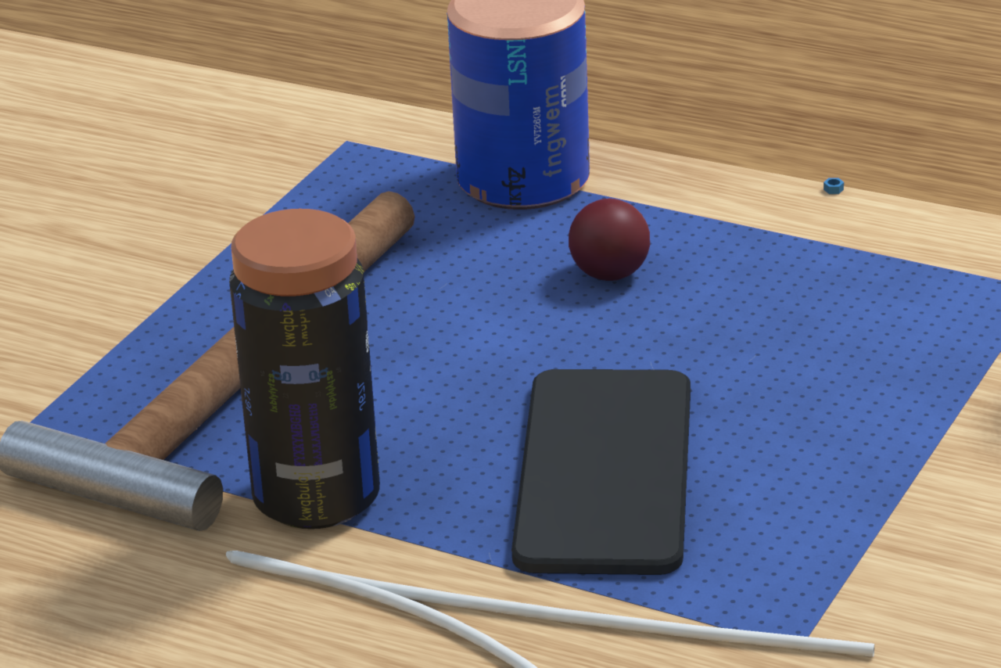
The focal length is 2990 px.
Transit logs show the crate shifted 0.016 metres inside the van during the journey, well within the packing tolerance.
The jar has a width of 0.06 metres.
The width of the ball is 0.04 metres.
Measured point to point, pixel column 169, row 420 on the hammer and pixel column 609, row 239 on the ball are 0.26 metres apart.
